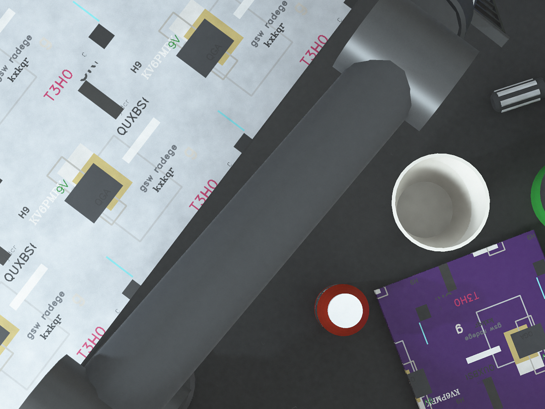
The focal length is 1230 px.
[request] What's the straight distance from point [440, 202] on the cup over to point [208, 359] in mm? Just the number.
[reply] 267
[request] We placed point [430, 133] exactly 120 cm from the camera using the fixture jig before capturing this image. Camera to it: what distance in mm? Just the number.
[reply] 1200
